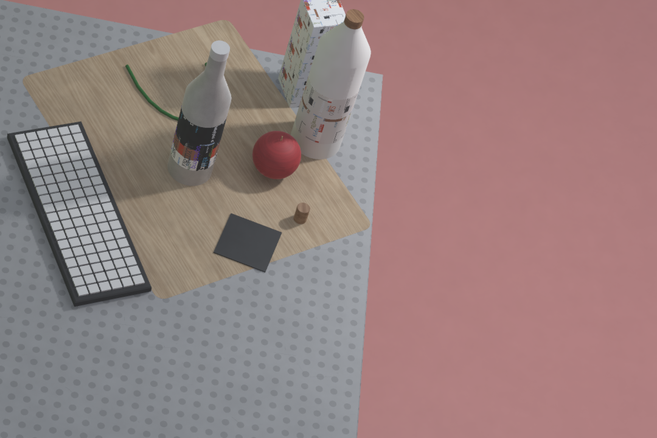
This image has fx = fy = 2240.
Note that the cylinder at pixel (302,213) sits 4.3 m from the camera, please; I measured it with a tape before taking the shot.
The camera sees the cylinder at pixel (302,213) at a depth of 4.3 m.
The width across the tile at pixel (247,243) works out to 0.1 m.
